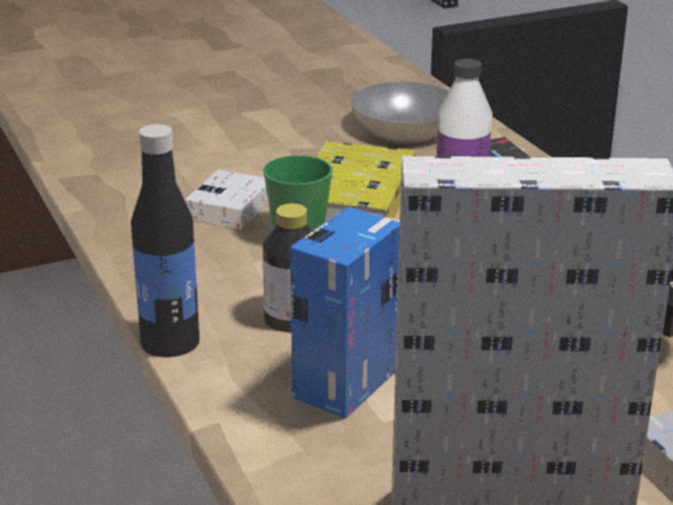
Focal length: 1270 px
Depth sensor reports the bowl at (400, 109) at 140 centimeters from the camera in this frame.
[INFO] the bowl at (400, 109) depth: 140 centimeters.
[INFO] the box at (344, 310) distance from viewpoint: 87.2 centimeters.
